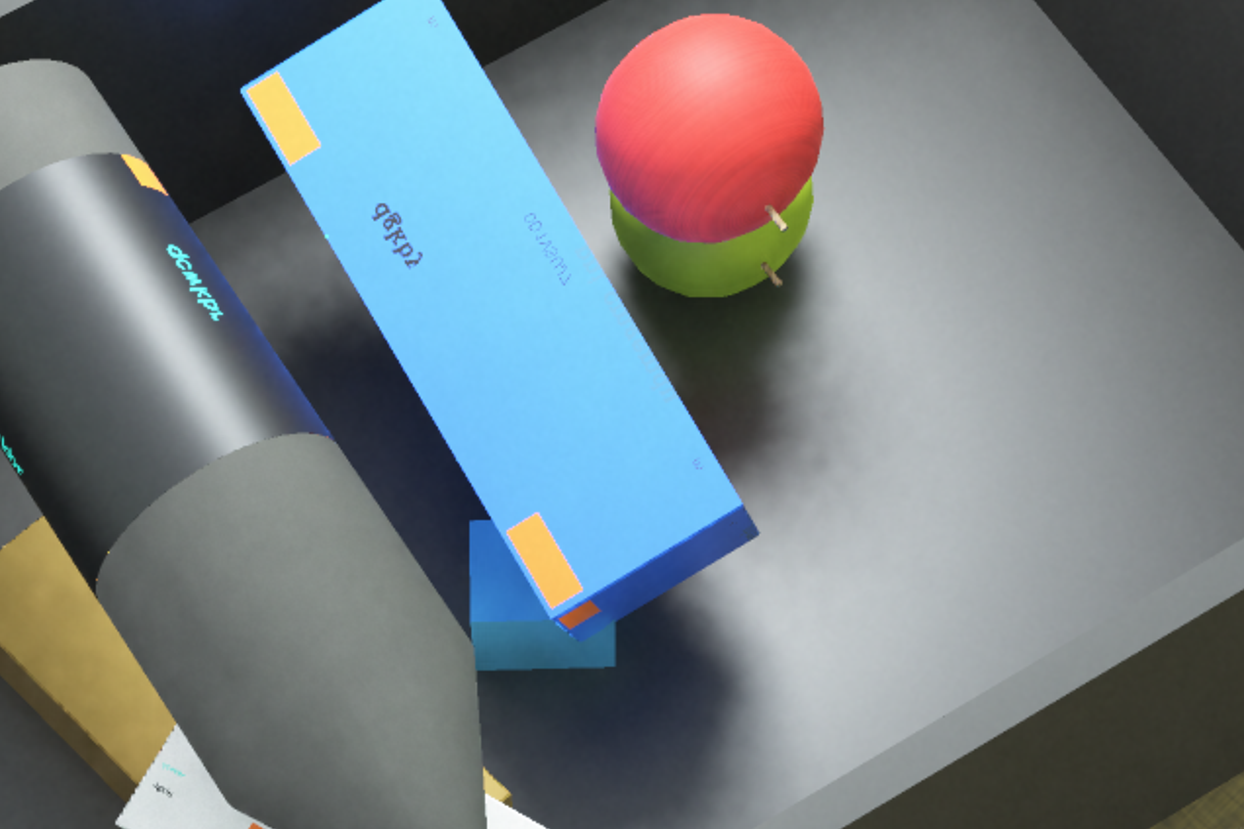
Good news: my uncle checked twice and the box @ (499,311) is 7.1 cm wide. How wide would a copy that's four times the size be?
Going by the figure you gave, it's 28.4 cm.
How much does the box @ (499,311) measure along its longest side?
It's 21.4 cm long.
